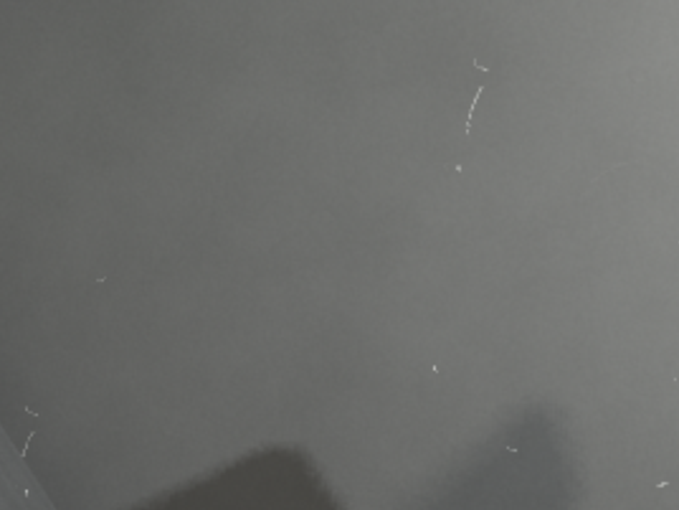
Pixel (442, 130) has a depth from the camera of 18 cm.
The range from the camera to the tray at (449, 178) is 18 cm.
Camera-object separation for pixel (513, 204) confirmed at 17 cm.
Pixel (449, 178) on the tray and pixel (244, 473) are 6 cm apart.
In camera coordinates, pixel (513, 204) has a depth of 17 cm.
